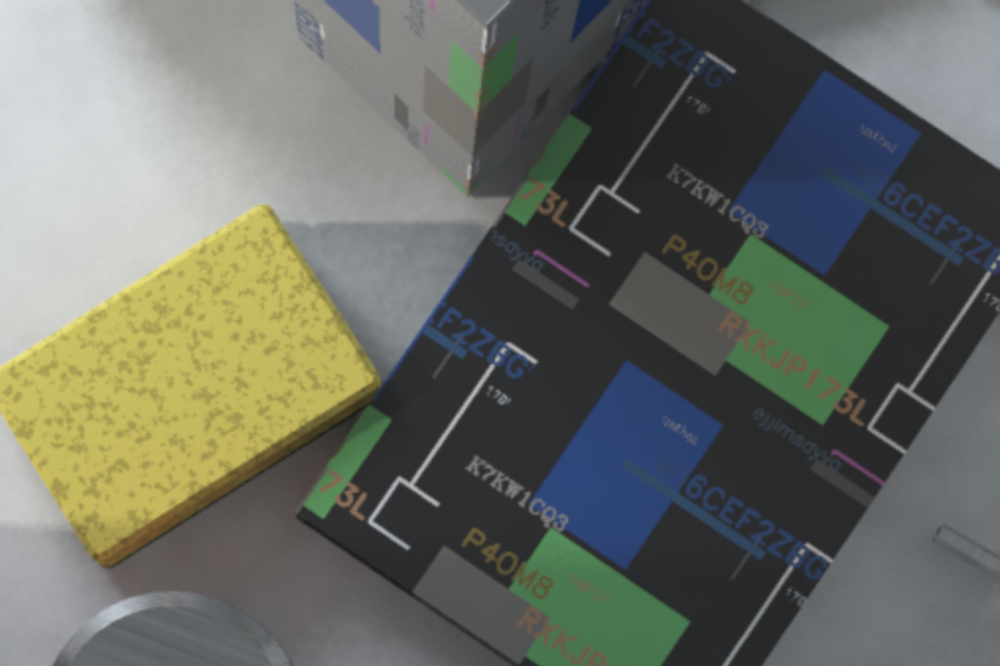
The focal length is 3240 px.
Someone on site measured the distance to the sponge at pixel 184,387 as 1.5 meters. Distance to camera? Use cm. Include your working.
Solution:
Depth ~ 150.0 cm (as stated)
No estimate is needed, so the answer is 150.0 cm.
